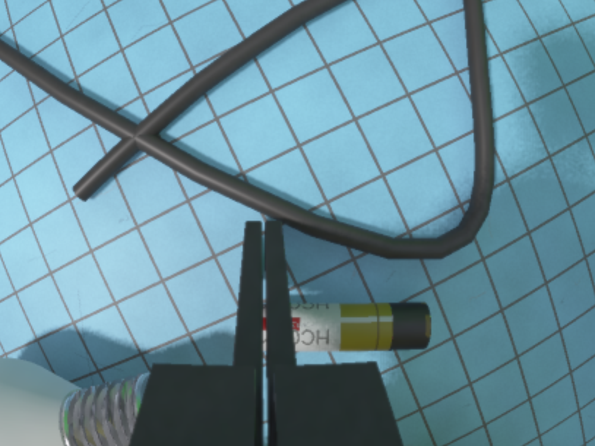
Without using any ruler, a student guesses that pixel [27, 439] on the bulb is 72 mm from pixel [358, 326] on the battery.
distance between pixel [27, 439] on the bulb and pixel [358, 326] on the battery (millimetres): 96
